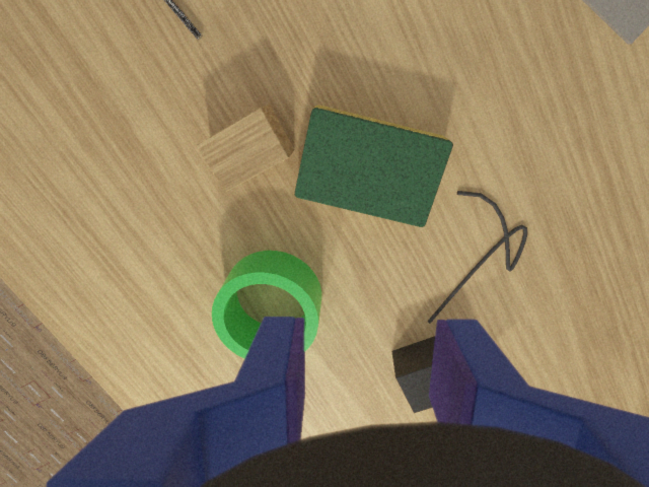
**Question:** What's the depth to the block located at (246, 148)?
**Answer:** 32.9 cm

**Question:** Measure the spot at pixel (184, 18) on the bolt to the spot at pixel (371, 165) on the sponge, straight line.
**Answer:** 18.6 cm

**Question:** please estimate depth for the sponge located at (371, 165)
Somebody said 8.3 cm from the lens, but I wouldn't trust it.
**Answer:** 33.4 cm

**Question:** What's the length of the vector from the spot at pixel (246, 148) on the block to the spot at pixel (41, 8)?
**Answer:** 20.1 cm

